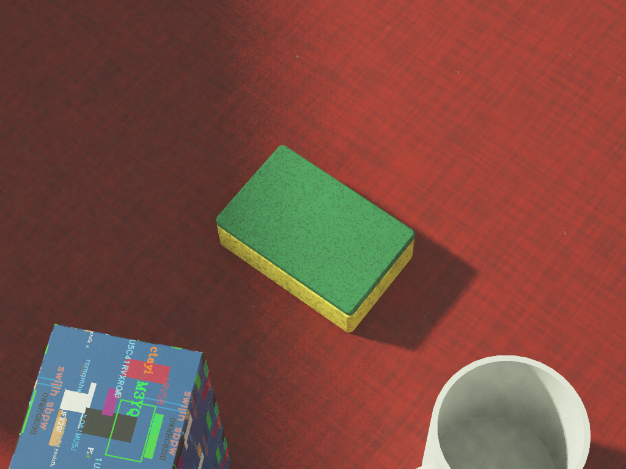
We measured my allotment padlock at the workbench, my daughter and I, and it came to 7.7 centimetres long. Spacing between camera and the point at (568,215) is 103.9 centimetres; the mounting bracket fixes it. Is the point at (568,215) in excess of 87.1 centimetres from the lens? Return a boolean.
True

